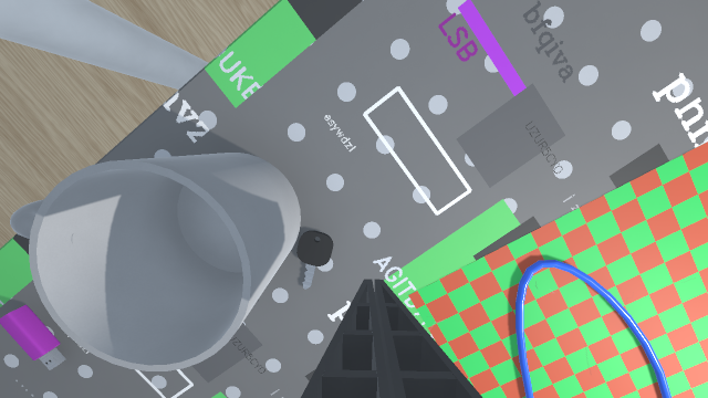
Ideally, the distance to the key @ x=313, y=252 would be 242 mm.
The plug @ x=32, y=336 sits 212 mm from the camera.
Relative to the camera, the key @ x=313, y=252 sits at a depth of 203 mm.
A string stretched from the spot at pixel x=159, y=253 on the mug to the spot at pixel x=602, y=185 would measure 279 mm.
